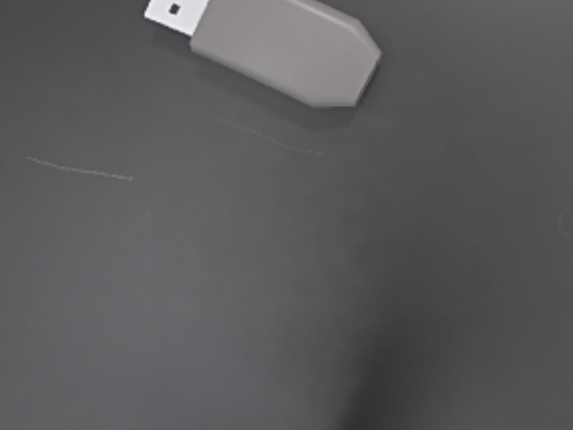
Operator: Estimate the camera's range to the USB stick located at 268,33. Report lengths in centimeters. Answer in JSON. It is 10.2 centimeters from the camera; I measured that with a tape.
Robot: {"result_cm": 10.2}
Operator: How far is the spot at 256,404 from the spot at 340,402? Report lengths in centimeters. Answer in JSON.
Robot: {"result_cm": 2.3}
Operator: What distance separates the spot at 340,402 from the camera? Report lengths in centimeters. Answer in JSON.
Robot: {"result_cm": 12.6}
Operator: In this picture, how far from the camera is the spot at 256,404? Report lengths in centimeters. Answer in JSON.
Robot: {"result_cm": 13.2}
